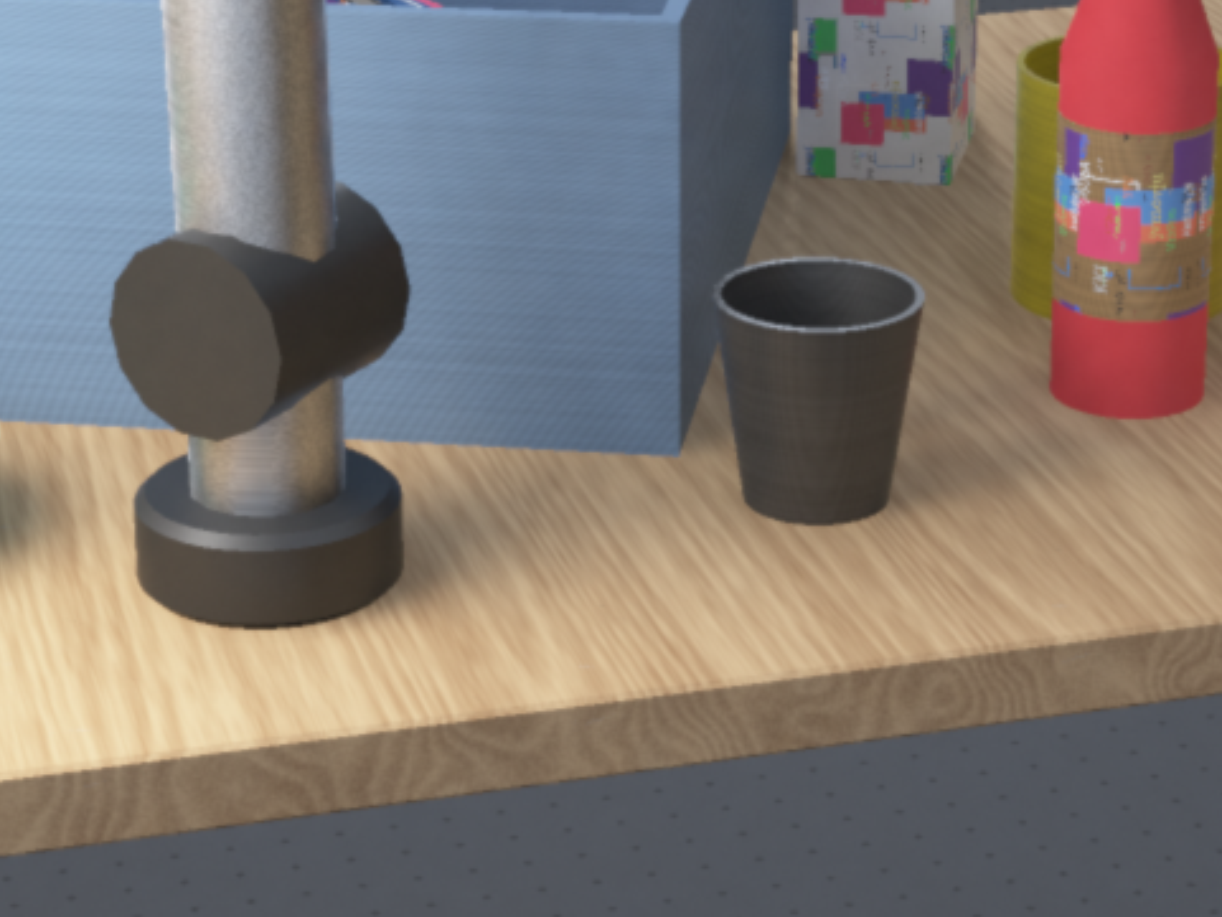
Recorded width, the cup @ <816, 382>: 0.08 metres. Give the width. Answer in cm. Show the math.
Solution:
Physical span = 8.0 cm (from the question)
So the width is 8.0 cm.
